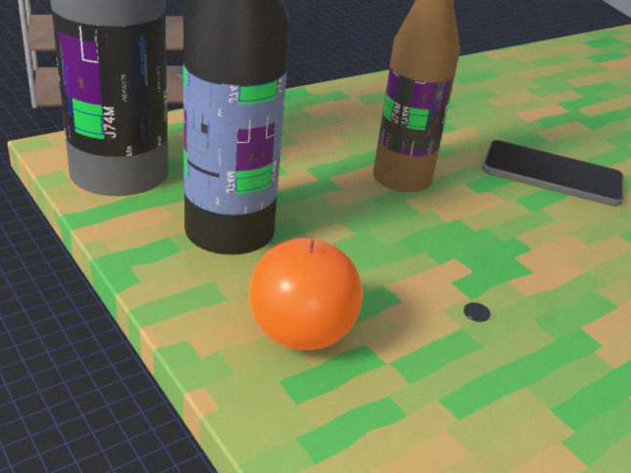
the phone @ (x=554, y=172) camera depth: 77.2 centimetres.
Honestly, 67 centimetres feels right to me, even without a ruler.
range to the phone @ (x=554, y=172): 77.2 centimetres.
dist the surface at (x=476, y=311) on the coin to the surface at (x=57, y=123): 191.8 centimetres.
